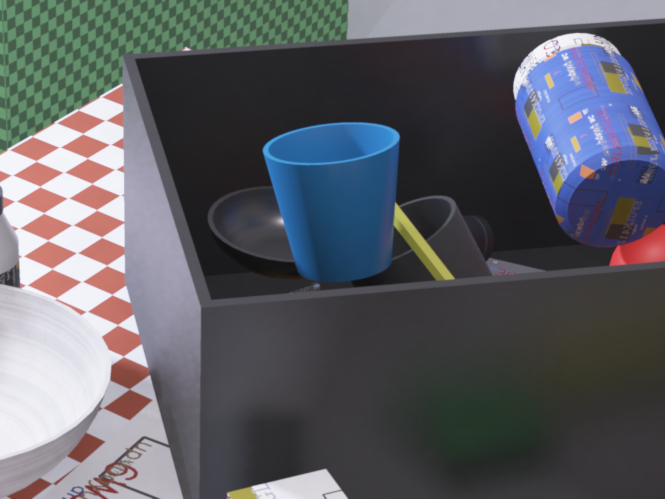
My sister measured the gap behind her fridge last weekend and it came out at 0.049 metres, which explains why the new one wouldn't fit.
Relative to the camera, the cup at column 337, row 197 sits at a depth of 1.5 metres.
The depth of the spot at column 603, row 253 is 1.8 metres.
